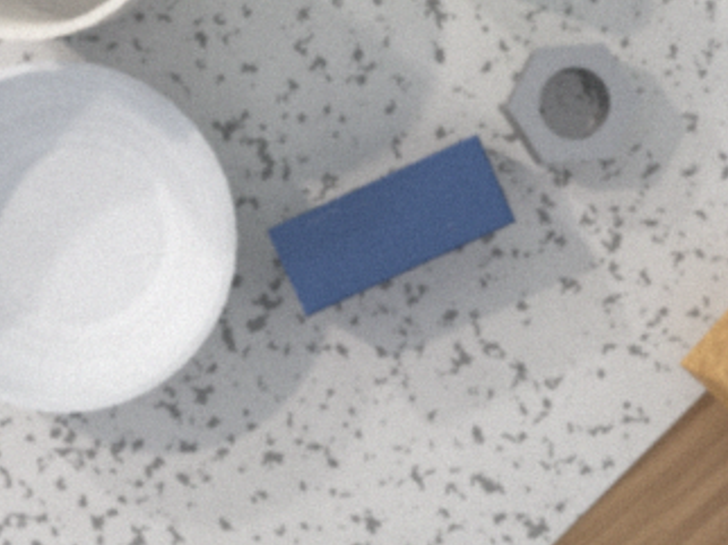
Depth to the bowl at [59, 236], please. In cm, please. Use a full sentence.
Seen from the camera, the bowl at [59, 236] lies at a depth of 48.4cm.
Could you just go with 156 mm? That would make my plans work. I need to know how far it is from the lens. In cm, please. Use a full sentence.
The range from the camera to the bowl at [59, 236] is 48.4cm.
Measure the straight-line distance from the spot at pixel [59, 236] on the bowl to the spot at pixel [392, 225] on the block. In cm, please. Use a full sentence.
The straight-line distance between the spot at pixel [59, 236] on the bowl and the spot at pixel [392, 225] on the block is 11.7cm.
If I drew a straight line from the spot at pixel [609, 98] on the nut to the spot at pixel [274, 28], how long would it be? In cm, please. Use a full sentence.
A straight line from the spot at pixel [609, 98] on the nut to the spot at pixel [274, 28] would be 11.7cm long.
